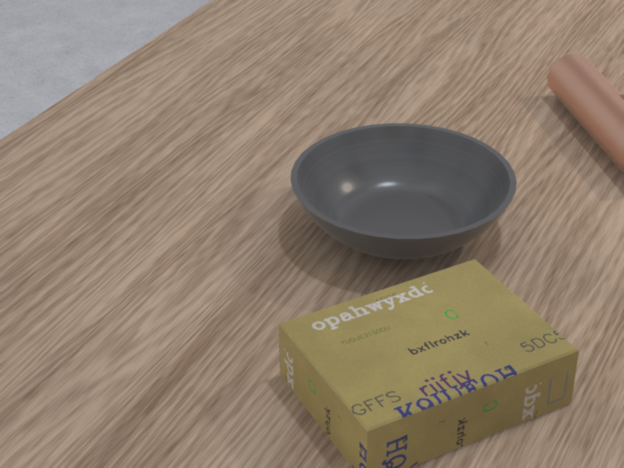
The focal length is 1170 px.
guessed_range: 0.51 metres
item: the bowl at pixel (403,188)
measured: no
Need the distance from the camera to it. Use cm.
58.9
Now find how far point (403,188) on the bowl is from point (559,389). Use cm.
16.6
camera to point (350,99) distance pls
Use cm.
68.1
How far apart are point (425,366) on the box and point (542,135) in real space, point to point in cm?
24.5
